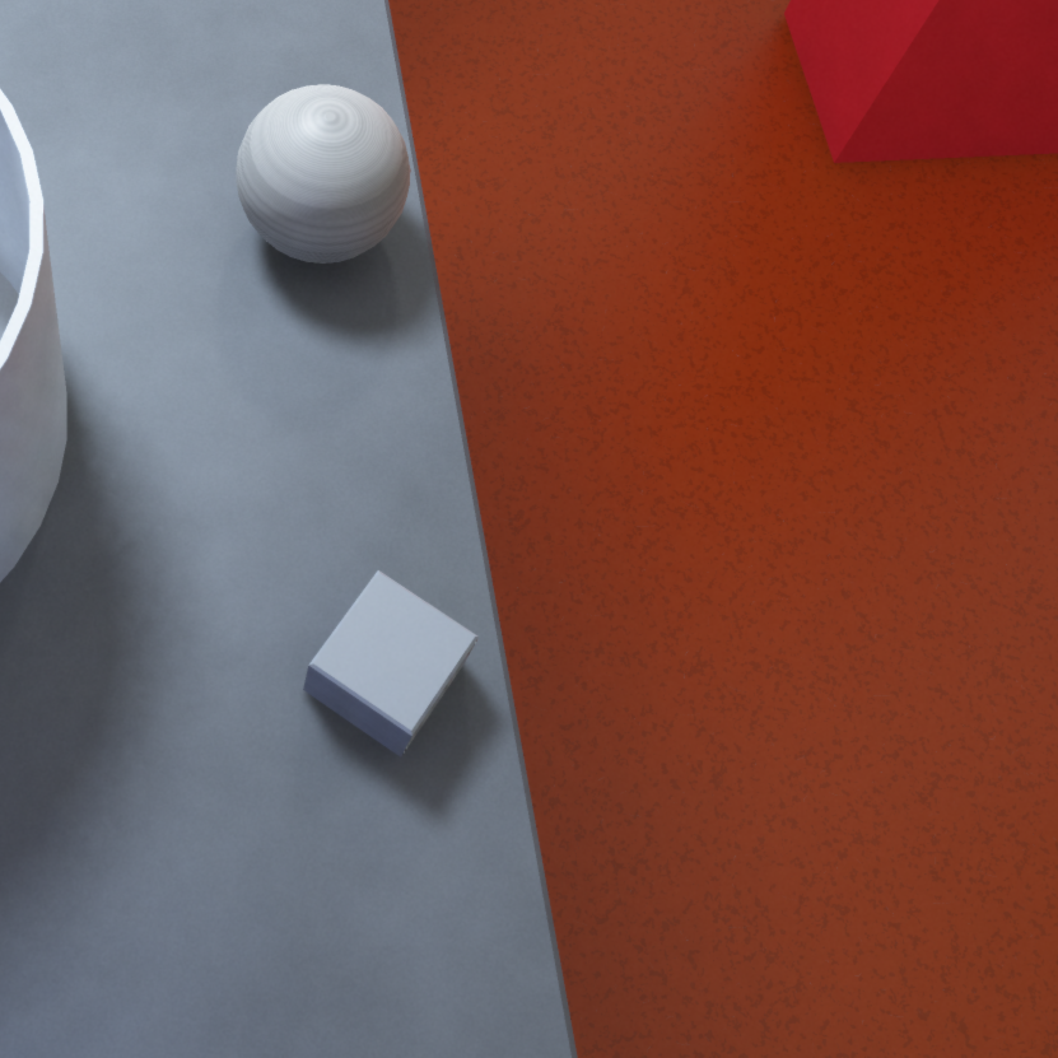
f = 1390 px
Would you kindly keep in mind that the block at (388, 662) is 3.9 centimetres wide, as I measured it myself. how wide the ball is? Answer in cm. About 6.1 centimetres
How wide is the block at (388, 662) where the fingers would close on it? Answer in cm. 3.9 centimetres
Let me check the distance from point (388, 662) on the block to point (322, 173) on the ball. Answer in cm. About 16.8 centimetres
